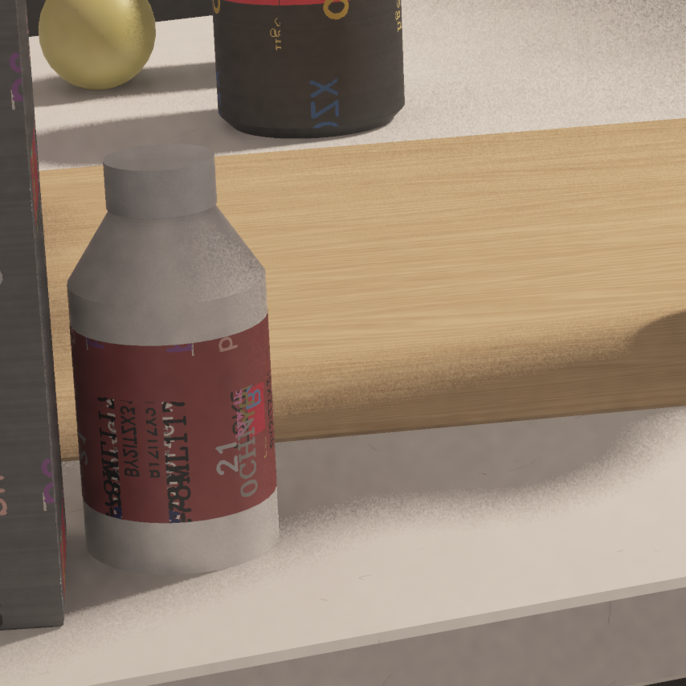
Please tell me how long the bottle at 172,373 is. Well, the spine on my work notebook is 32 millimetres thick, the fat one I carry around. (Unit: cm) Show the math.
Distance: about 75.1 cm
Endpoints: (157, 144), (184, 573)
Size in the image = sqrt((184 - 157)^2 + (573 - 144)^2) = 430 px
Focal length: about 2780 px
True size = distance * size in the image / focal length = 75.1 * 430 / 2780 = 11.6 cm
